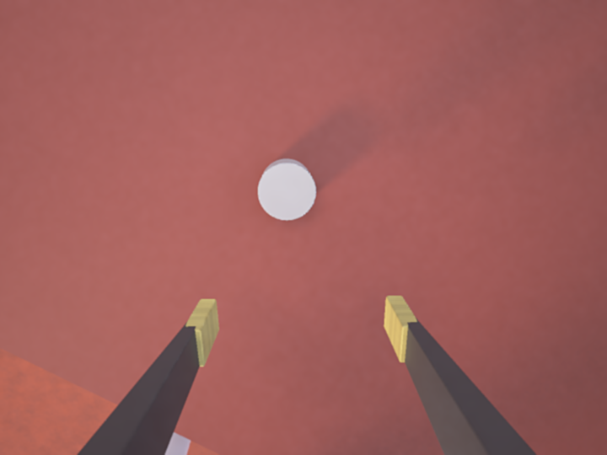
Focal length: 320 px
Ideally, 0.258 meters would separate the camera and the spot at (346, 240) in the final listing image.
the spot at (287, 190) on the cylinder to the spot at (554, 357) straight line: 0.268 meters.
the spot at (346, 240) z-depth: 0.223 meters.
